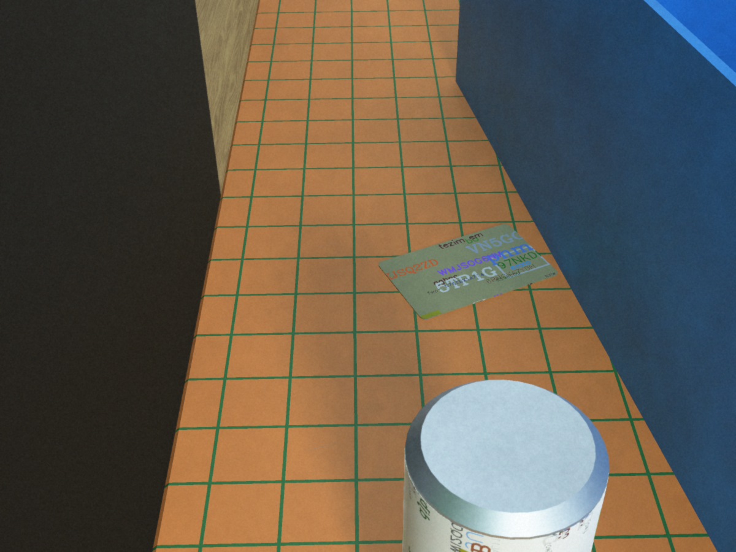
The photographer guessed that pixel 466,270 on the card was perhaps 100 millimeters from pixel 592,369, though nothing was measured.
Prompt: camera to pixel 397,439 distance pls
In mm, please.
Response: 414

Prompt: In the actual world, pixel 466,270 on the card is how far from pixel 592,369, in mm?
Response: 95

